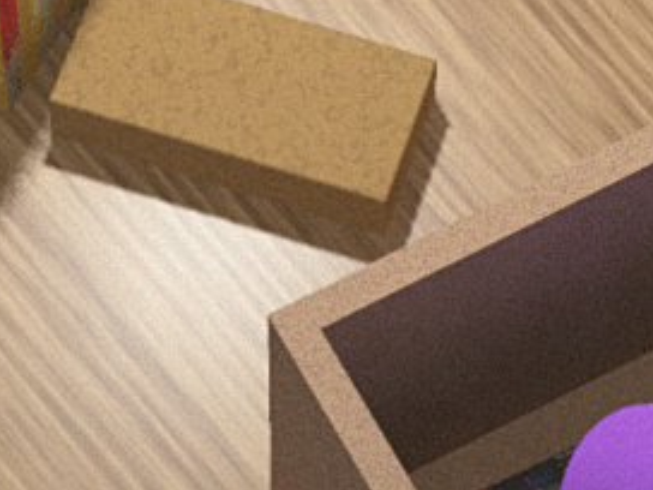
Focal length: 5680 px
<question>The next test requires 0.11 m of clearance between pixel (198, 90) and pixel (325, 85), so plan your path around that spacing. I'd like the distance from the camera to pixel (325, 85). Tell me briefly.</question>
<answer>Roughly 2.06 m.</answer>
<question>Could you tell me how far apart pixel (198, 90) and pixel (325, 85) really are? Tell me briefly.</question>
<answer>Around 0.05 m.</answer>
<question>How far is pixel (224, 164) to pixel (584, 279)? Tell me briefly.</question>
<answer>Straight line: 0.17 m.</answer>
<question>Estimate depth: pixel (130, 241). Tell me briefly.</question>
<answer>The depth is 2.07 m.</answer>
